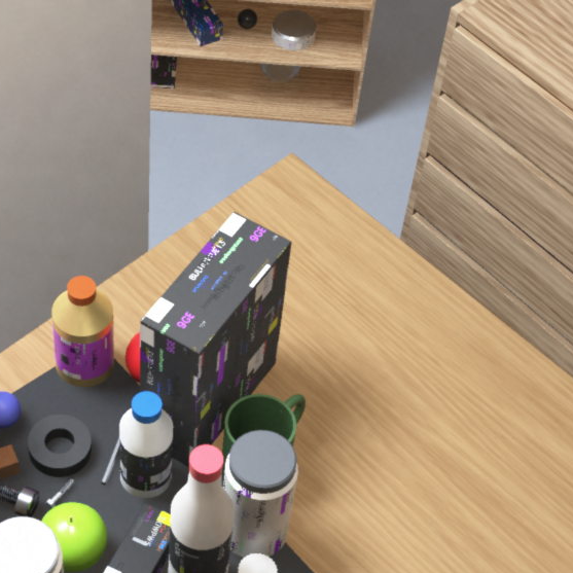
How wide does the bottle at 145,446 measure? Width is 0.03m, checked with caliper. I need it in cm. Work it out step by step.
Real size ≈ 3.0 cm (given)
There's nothing to calculate: the width is 3.0 cm.
